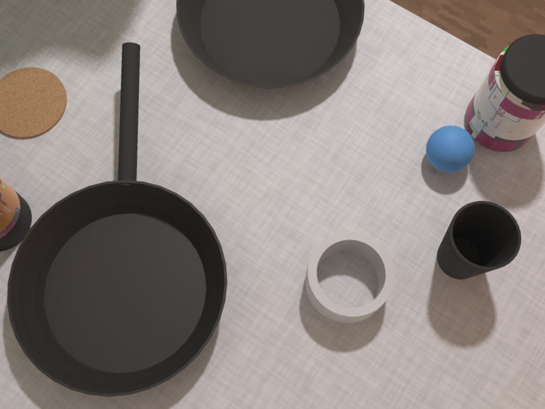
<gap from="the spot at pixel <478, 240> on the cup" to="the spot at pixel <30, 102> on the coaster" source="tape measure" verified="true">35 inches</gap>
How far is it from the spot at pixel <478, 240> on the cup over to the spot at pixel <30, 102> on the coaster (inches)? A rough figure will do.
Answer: 35 inches.
